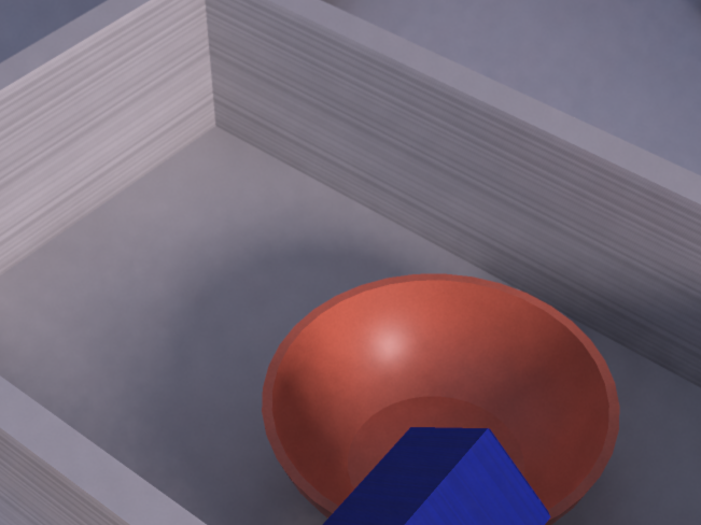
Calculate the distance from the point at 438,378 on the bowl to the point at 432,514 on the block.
Roughly 122 mm in a straight line.
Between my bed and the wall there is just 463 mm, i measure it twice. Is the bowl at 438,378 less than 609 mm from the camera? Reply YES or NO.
YES.
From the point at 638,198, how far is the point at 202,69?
Looks like 187 mm.
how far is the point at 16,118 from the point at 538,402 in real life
Approximately 196 mm.
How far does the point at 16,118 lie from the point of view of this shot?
Somewhere near 480 mm.
